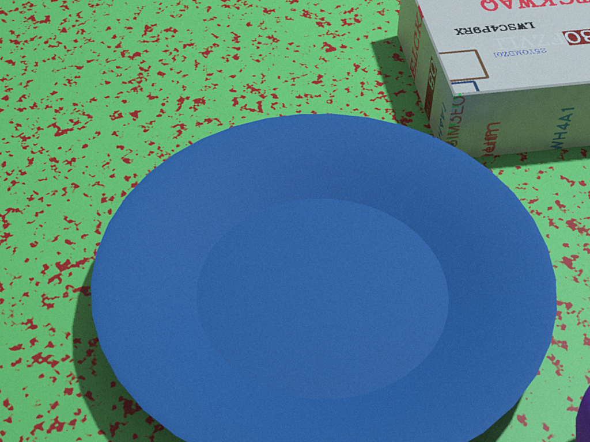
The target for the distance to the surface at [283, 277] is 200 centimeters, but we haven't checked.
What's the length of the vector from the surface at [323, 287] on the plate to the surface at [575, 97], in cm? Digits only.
14.1
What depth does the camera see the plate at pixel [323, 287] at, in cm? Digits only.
35.1
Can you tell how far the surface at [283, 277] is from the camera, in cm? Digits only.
35.4
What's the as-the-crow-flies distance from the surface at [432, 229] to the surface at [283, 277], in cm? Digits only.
6.6
